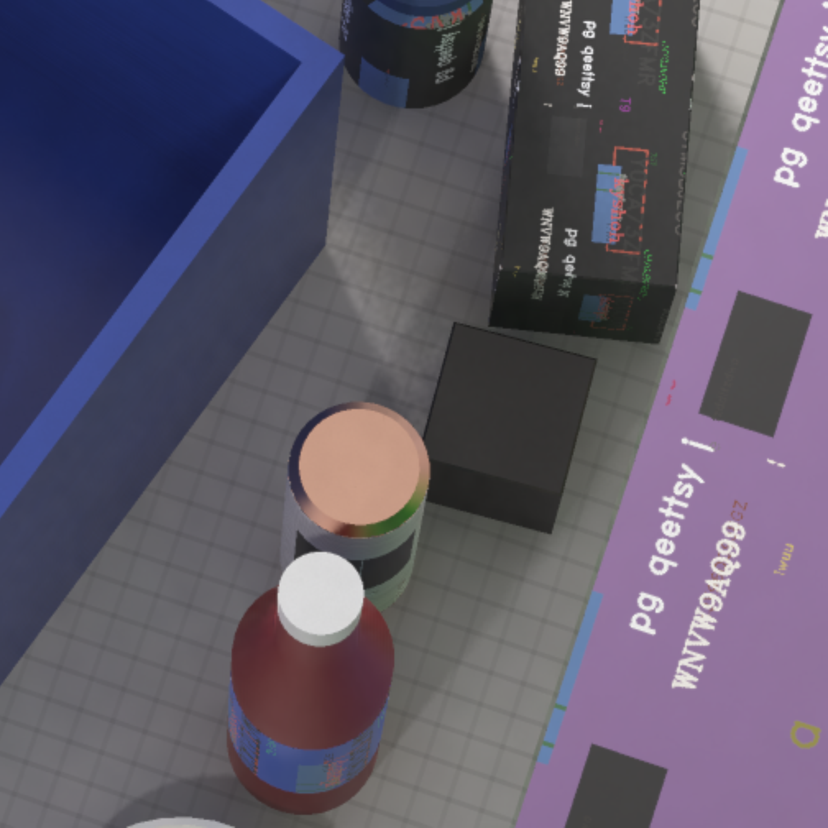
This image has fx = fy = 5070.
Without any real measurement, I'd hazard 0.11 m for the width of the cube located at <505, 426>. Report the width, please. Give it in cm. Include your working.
Depth ~ 197.7 cm
Endpoints: (431, 409), (574, 446)
Apparent span = sqrt((574 - 431)**2 + (446 - 409)**2) = 148 px
True span = depth * apparent span / focal length = 197.7 * 148 / 5070 = 5.8 cm
